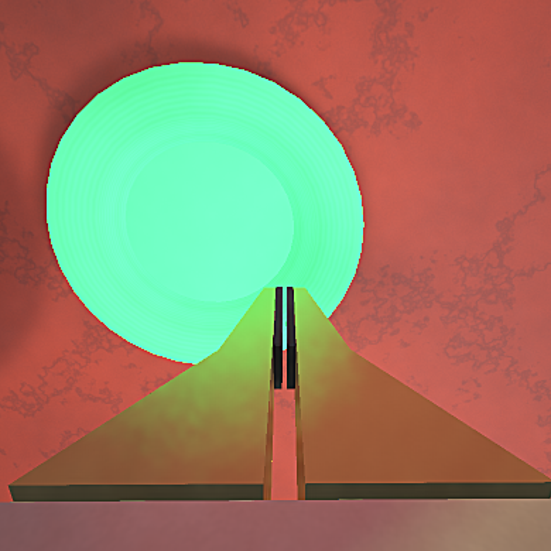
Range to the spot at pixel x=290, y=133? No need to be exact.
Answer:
19 cm.
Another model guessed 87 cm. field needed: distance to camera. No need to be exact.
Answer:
19 cm.
